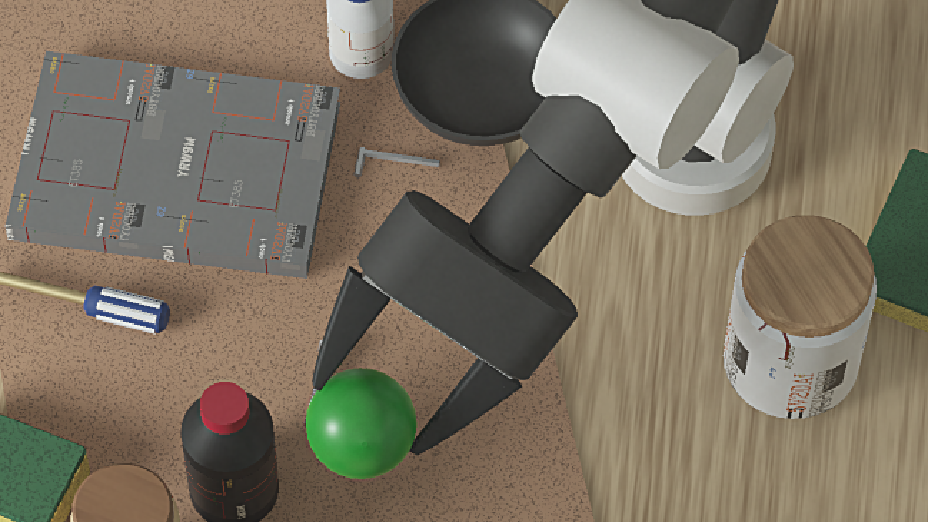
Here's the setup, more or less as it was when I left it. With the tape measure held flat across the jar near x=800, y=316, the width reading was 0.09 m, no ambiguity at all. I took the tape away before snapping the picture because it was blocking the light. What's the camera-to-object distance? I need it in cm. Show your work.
Actual size ≈ 9.0 cm (your figure)
Edge pixels: (732, 300), (867, 332)
Apparent size = sqrt((867 - 732)^2 + (332 - 300)^2) = 139 px
Focal length ≈ 3450 px
Distance from the camera = focal length * actual size / apparent size = 3450 * 9.0 / 139 = 223.4 cm
